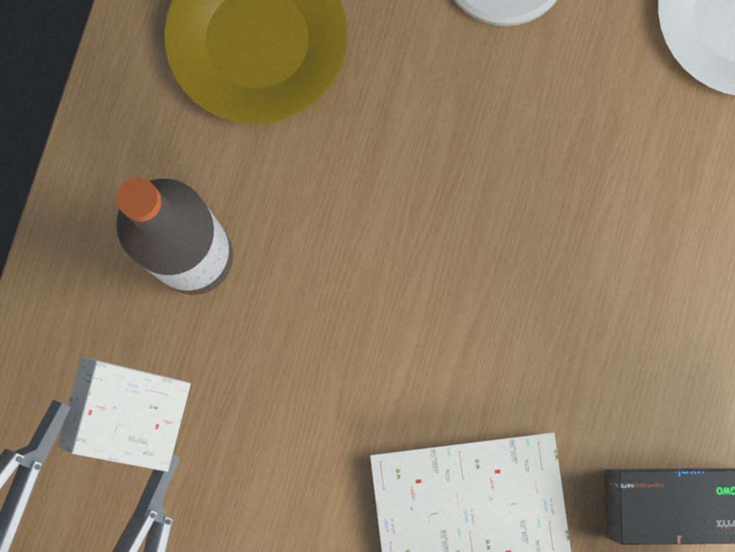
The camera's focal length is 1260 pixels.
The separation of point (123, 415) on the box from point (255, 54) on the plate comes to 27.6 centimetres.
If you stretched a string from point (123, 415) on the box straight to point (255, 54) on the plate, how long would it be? 27.6 centimetres
